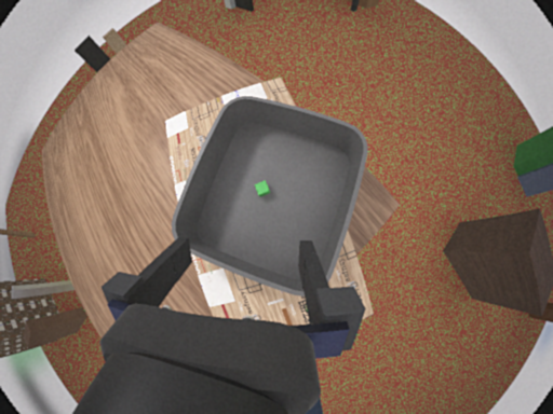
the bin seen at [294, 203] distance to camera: 329 mm
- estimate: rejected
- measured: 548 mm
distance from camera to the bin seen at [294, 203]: 548 mm
